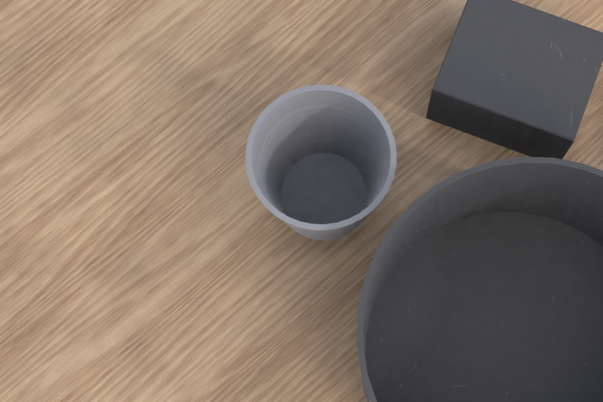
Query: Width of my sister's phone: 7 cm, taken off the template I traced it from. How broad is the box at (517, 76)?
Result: I'd say 8 cm.
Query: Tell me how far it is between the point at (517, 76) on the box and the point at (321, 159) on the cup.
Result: Looks like 12 cm.
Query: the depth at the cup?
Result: Roughly 64 cm.
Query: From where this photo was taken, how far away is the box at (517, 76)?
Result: About 61 cm from the camera.
